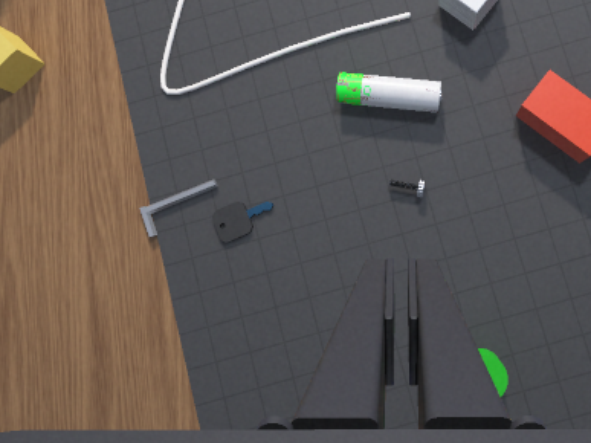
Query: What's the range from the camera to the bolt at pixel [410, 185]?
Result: 39.7 cm
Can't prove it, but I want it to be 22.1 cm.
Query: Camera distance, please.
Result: 39.7 cm
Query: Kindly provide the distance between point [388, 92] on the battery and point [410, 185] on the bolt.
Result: 6.4 cm
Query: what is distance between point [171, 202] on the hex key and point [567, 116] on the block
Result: 27.3 cm
